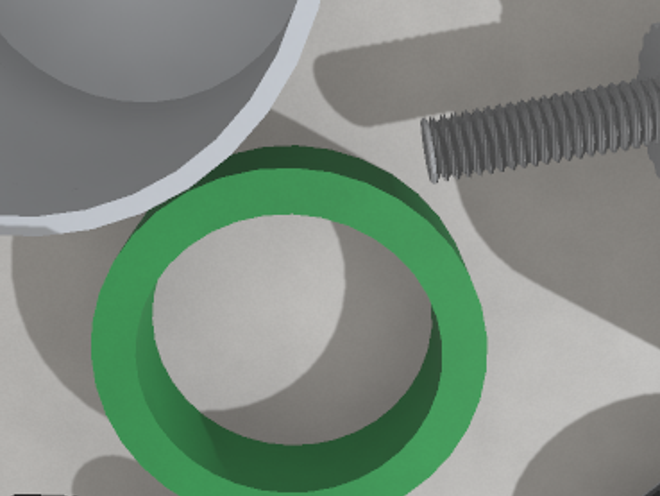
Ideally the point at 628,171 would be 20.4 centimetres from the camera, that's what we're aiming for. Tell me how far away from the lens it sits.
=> Estimated at 23.4 centimetres.
